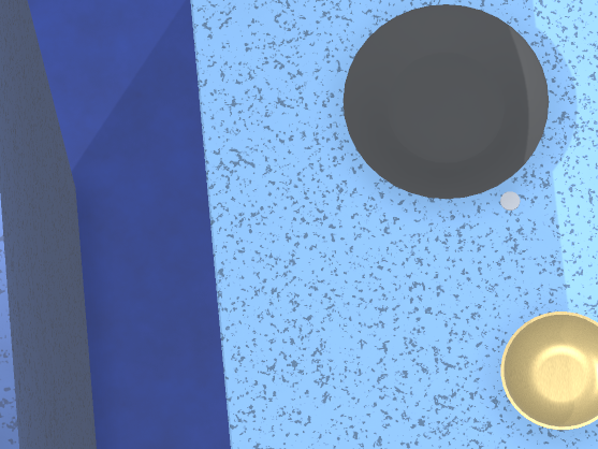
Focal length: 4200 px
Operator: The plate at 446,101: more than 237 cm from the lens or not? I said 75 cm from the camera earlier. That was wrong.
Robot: yes
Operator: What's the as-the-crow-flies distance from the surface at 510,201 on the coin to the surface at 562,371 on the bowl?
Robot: Around 18 cm, point to point.
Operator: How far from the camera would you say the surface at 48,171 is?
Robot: Somewhere near 456 cm.
